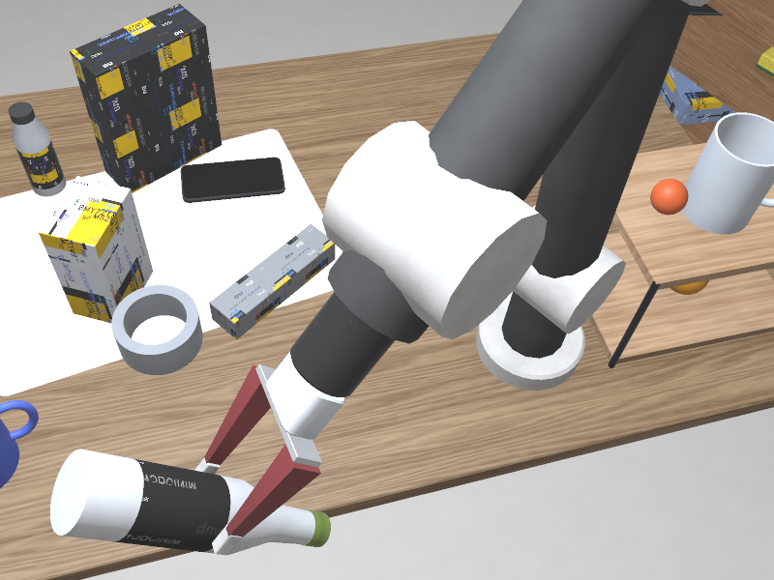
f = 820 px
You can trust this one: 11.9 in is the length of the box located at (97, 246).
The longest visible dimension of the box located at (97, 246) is 11.9 in.
